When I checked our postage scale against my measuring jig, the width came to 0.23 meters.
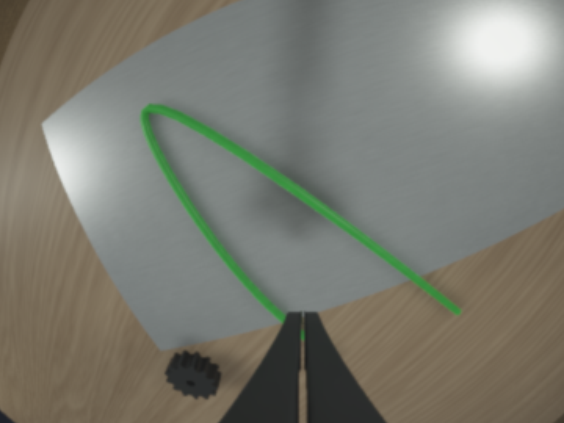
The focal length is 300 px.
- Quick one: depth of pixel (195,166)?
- 0.179 meters.
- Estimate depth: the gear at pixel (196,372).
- 0.213 meters.
